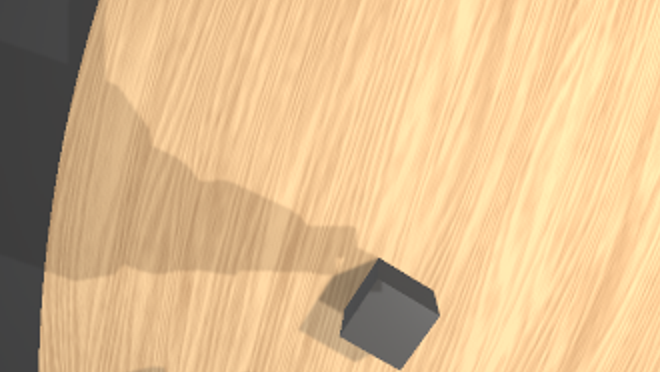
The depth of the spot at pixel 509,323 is 0.23 metres.
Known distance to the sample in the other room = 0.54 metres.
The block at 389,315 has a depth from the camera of 0.21 metres.
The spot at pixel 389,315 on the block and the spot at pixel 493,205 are 0.07 metres apart.
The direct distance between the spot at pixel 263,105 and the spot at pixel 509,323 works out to 0.15 metres.
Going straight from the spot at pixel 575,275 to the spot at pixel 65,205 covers 0.25 metres.
